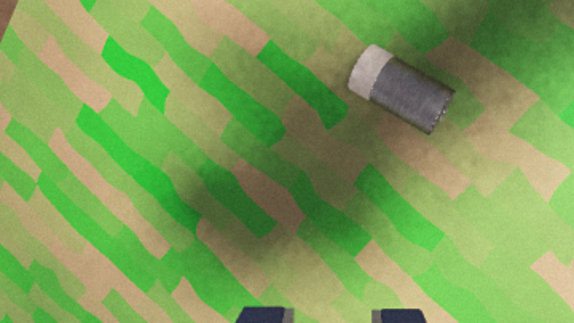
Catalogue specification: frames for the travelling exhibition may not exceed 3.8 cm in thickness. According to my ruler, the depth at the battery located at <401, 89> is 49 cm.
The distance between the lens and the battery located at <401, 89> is 49 cm.
